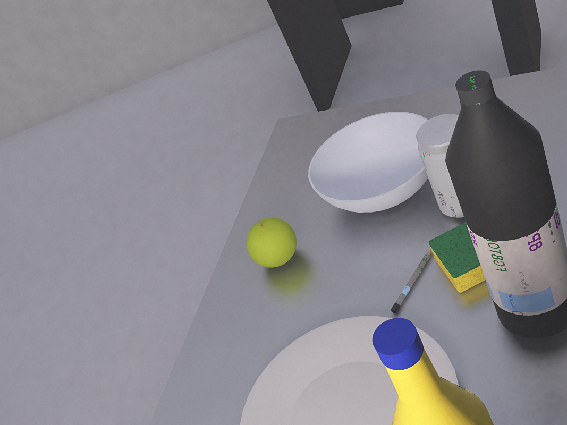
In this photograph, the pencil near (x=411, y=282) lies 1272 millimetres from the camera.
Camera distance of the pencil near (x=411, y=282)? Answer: 1272 millimetres.
